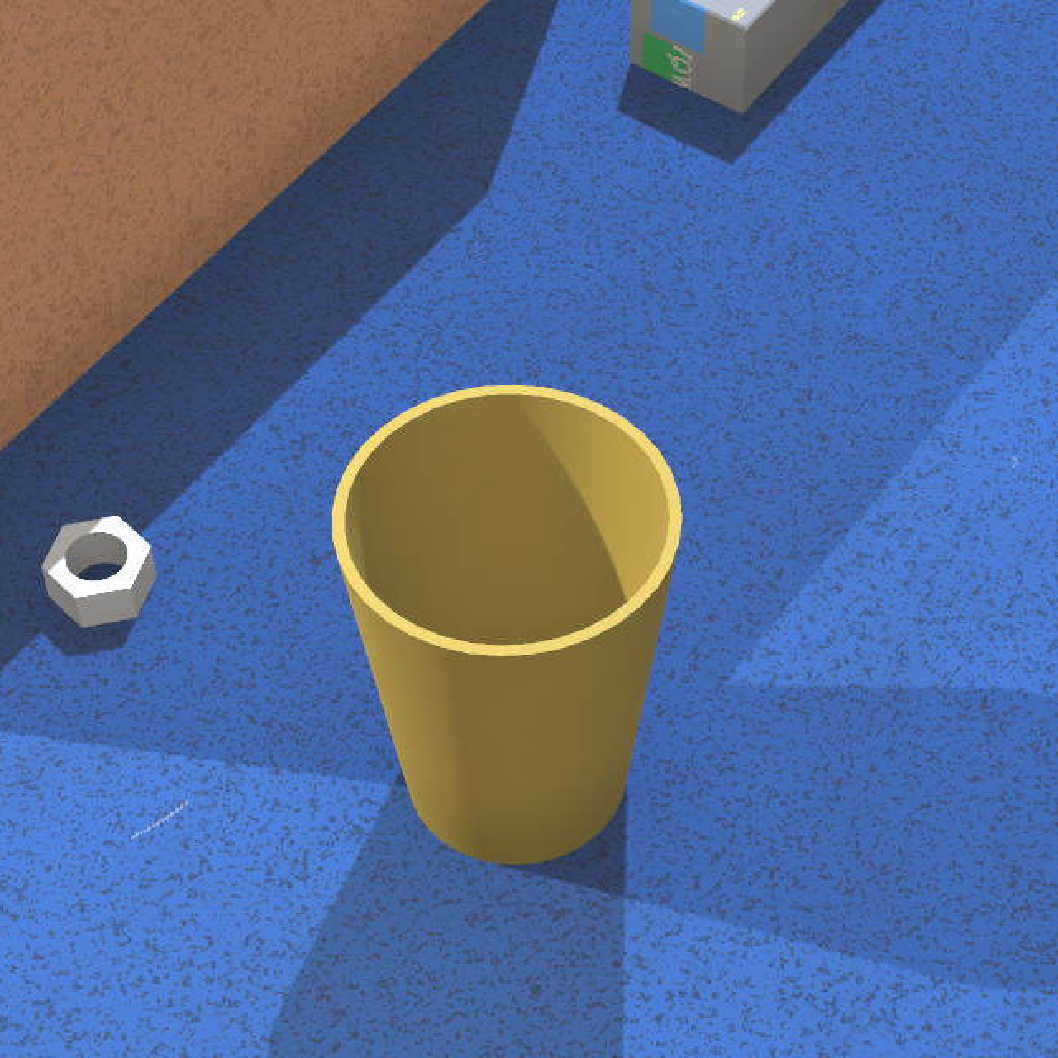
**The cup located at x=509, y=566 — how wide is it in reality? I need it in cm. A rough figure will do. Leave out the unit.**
8

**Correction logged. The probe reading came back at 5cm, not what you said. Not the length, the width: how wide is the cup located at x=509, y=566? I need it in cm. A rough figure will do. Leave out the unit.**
5

